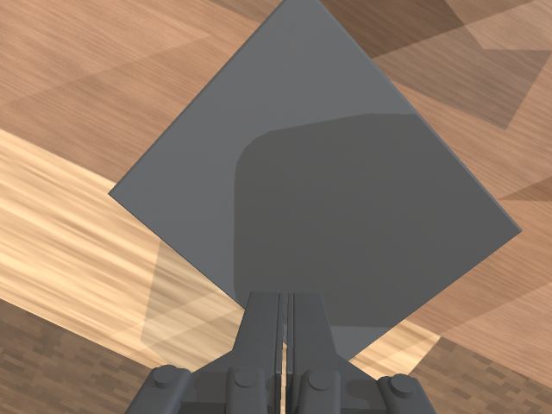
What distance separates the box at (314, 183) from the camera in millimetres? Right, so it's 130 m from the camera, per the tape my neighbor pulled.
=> It looks closer to 128 millimetres, so I'd double-check that 130 m.
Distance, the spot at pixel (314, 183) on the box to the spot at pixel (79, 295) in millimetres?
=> ~196 millimetres
